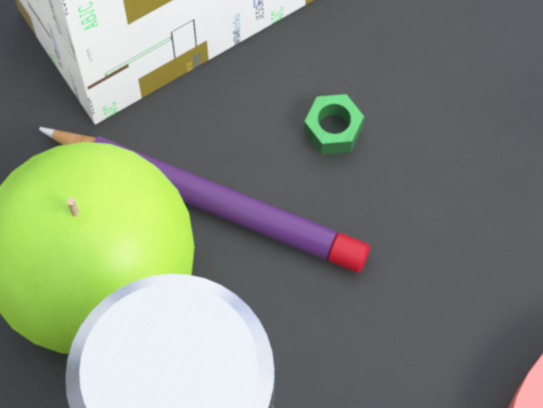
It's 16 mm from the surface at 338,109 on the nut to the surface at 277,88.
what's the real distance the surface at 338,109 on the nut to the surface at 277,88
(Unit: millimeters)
16 mm
